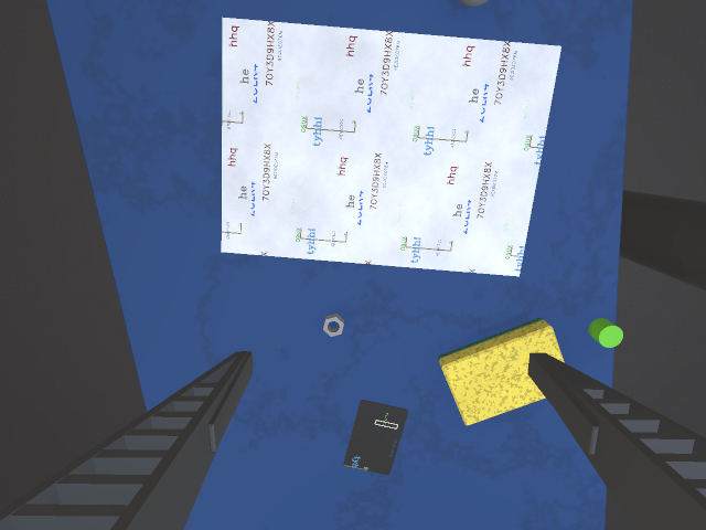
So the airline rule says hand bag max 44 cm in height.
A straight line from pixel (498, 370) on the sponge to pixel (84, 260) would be 133.2 cm long.
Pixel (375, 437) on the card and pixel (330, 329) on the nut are 13.9 cm apart.
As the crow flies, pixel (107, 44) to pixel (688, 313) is 162.3 cm.
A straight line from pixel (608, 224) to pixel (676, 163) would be 109.1 cm long.
